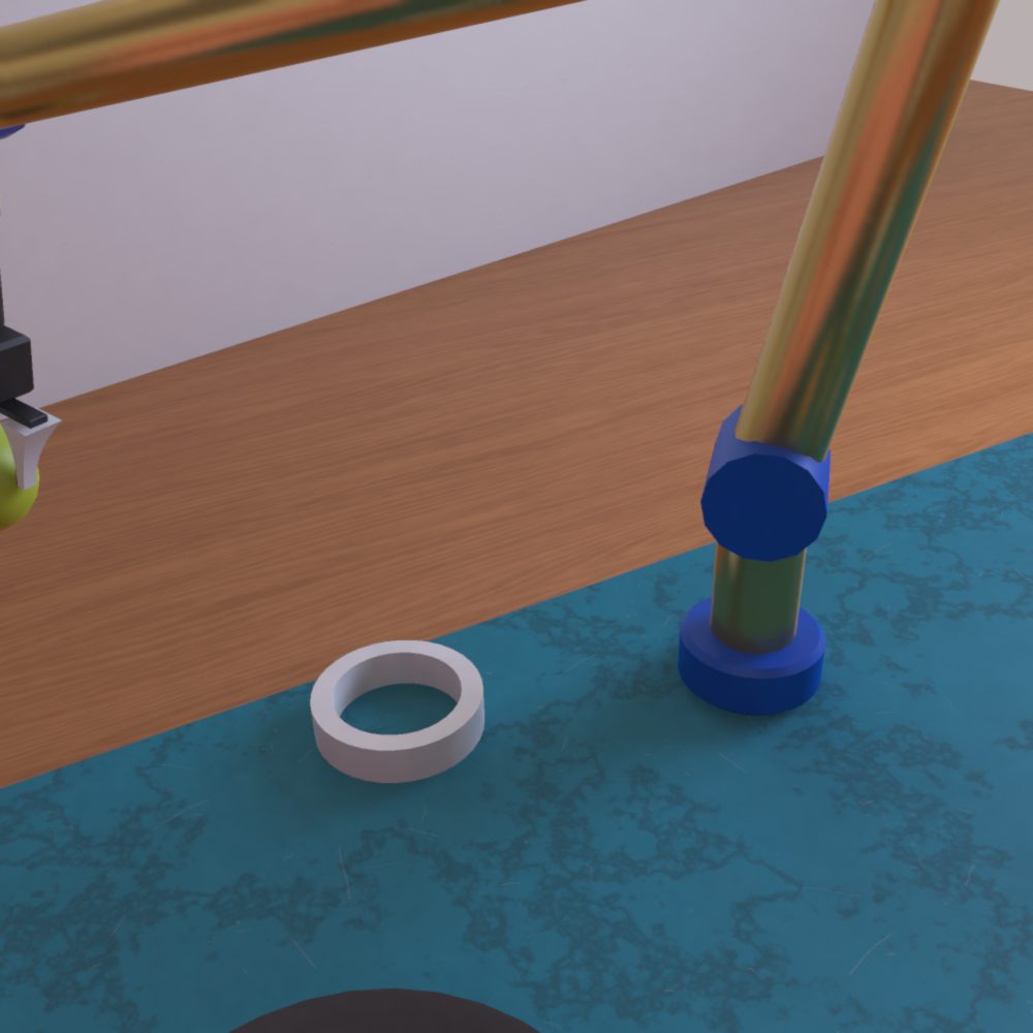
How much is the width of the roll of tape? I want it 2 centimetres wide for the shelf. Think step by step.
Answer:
Depth ~ 66.3 cm
Endpoints: (311, 711), (483, 711)
Size in the image = 483 - 311 = 172 px
Focal length ~ 1150 px
Real size = depth * size in the image / focal length = 66.3 * 172 / 1150 = 9.9 cm
